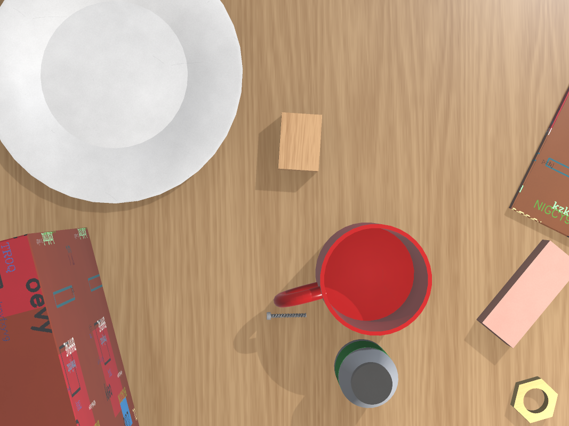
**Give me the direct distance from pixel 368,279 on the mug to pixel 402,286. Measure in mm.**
28mm

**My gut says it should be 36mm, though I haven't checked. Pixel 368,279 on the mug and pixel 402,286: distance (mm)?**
28mm

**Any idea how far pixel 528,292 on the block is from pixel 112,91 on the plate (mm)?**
371mm

